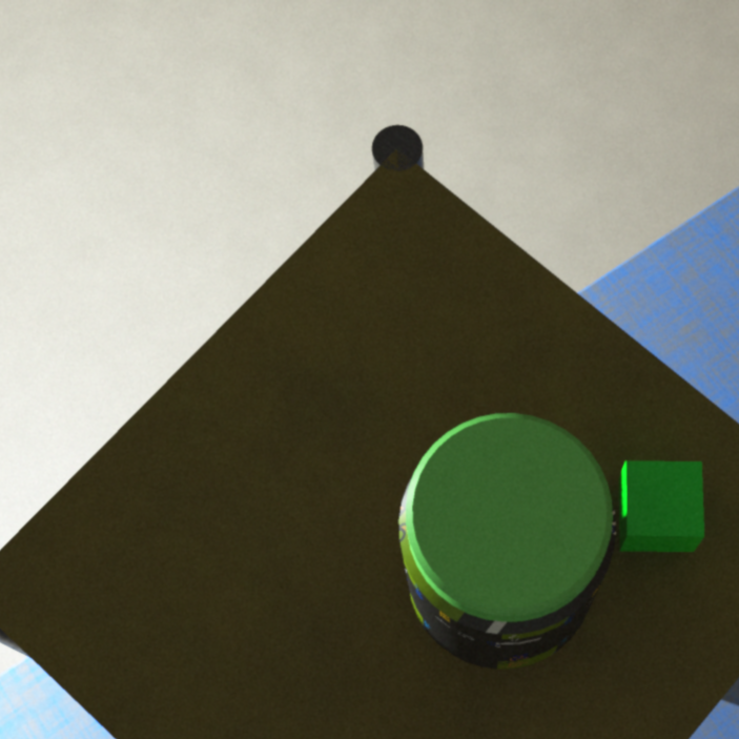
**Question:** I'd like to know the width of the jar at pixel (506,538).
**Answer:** Roughly 6.5cm.

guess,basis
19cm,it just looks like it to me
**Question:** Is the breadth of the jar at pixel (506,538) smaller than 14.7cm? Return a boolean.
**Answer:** True

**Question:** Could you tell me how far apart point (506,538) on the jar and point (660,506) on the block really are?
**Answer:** Roughly 10.1cm.

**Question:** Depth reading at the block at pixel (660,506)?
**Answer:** Roughly 52.8cm.

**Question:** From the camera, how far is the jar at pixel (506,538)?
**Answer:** Roughly 44.3cm.

